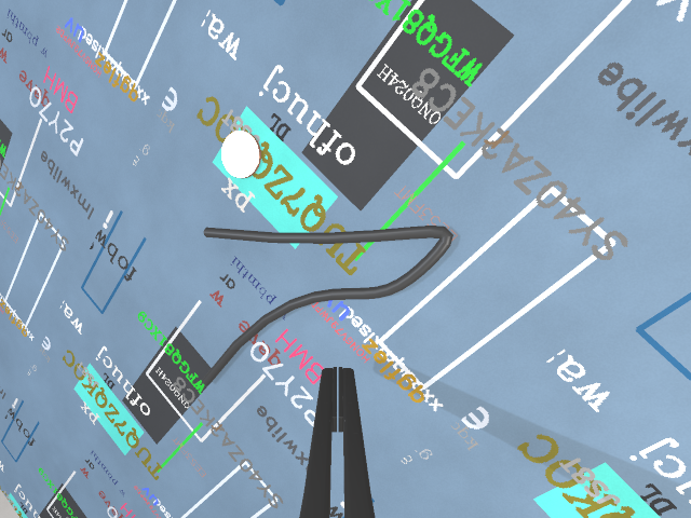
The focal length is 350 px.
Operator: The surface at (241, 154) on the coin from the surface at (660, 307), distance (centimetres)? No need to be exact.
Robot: 20 cm.
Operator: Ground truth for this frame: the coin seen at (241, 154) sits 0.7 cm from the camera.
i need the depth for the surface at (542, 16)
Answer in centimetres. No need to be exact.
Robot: 13 cm.
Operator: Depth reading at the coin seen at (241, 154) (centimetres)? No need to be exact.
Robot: Roughly 18 cm. The 0.7 cm figure must have the wrong number or unit.
